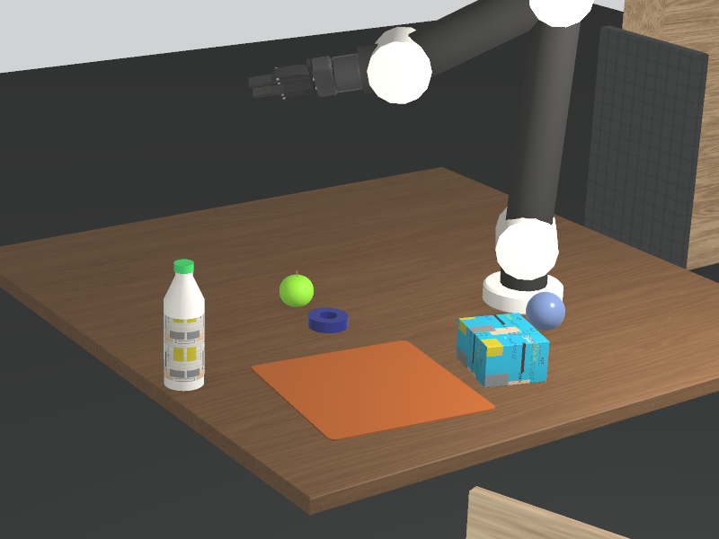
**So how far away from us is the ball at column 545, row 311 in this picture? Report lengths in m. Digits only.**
2.92

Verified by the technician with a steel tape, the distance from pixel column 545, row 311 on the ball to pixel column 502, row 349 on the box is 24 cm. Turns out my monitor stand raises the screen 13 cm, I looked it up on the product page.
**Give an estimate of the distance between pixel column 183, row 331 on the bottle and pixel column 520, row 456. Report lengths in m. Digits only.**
1.55

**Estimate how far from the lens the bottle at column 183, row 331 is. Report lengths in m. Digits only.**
2.75

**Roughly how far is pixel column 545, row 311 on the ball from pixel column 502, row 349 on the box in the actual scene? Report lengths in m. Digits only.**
0.24

